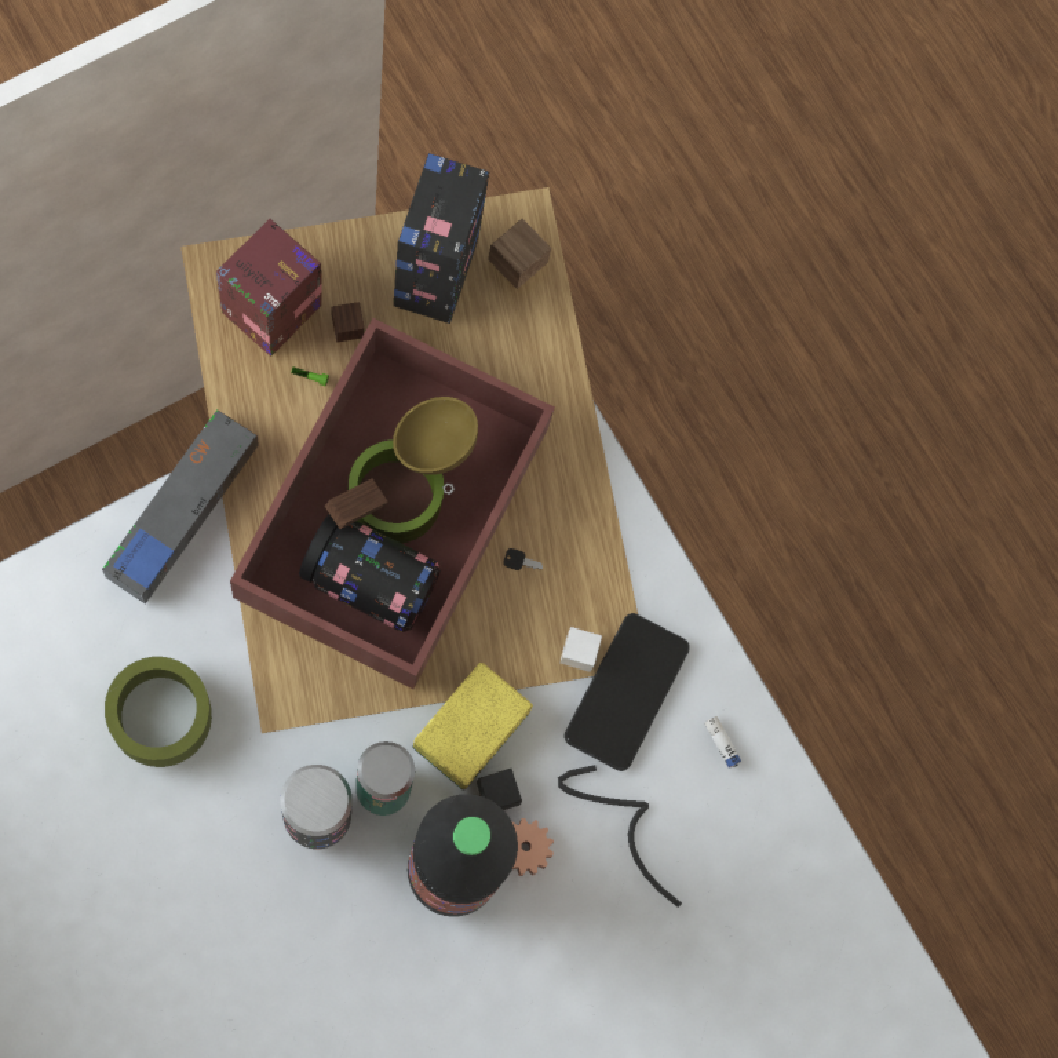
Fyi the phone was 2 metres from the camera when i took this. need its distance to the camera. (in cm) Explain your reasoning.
Distance from the camera = 200.0 cm, as given
No estimate is needed, so the answer is 200.0 cm.
